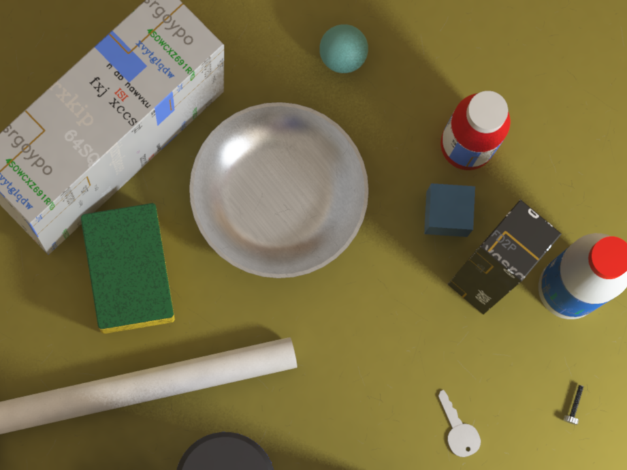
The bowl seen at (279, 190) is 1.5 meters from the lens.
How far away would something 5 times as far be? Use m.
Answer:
7.5 meters.
